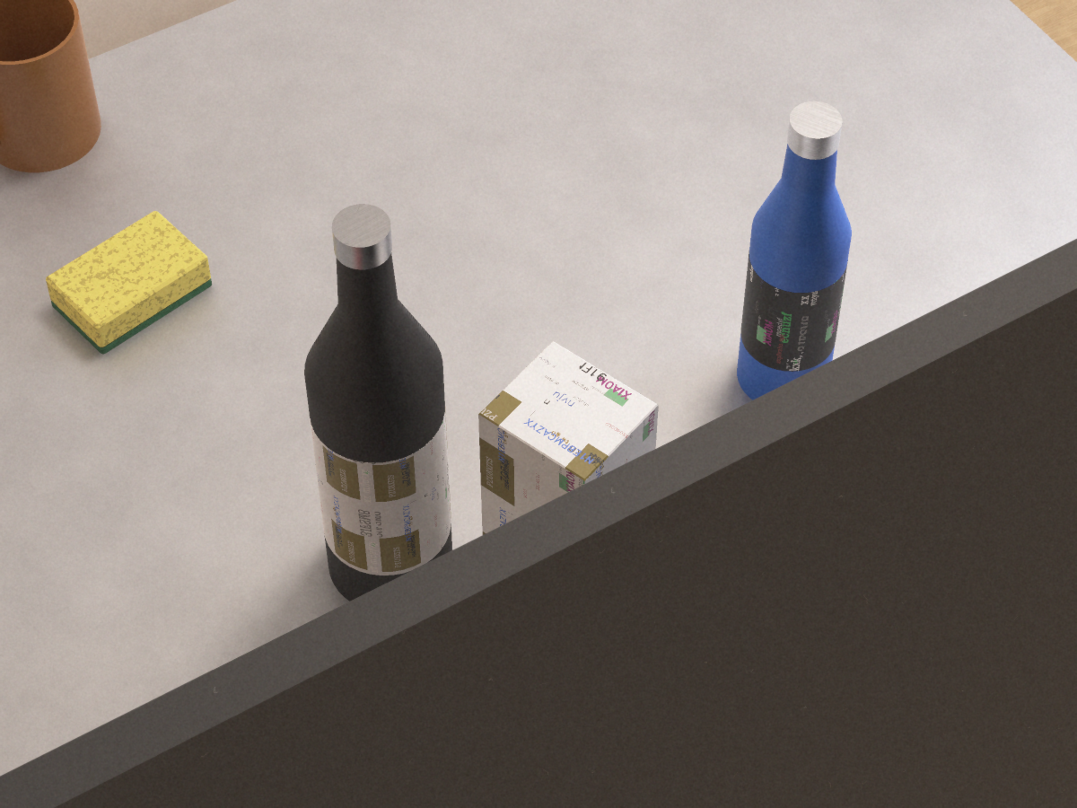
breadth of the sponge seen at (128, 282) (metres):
0.06
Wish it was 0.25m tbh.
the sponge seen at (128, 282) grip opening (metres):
0.06
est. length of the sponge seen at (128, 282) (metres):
0.1
